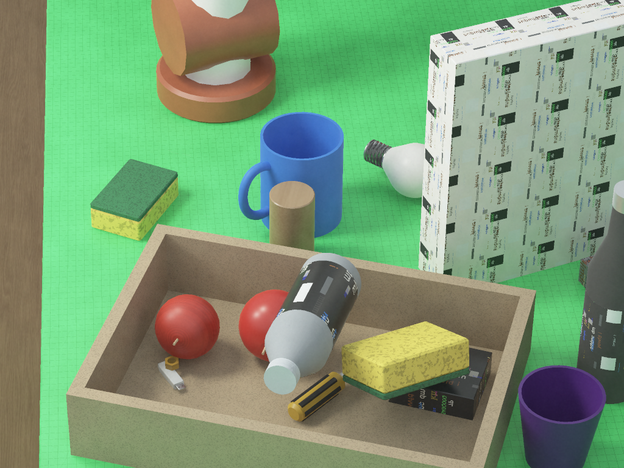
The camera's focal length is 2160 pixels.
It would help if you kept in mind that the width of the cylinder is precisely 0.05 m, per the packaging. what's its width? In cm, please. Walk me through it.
Physical size = 5.0 cm (given)
Answer: 5.0 cm
